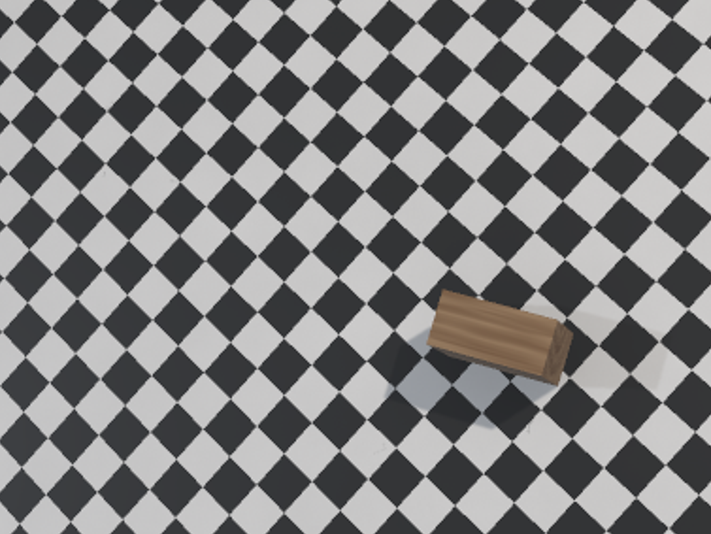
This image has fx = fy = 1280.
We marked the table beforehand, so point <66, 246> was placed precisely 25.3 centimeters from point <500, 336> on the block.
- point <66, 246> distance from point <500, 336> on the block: 25.3 centimeters.
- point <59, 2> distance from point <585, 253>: 32.6 centimeters.
